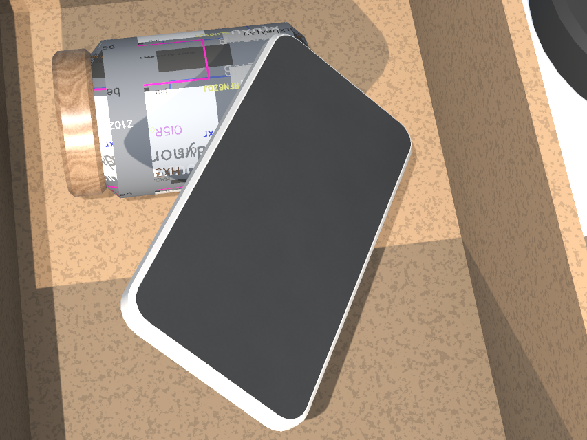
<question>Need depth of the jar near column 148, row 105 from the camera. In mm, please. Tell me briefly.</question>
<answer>466 millimeters, roughly.</answer>
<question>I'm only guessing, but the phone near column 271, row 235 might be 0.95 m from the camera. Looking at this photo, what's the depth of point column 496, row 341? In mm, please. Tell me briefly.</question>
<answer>It's roughly 487 millimeters from the lens.</answer>
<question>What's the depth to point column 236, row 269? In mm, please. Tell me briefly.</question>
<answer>It's about 403 millimeters away.</answer>
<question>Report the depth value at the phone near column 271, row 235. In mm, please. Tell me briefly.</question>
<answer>About 418 millimeters.</answer>
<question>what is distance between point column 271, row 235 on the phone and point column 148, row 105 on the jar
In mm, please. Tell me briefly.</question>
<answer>~84 millimeters</answer>
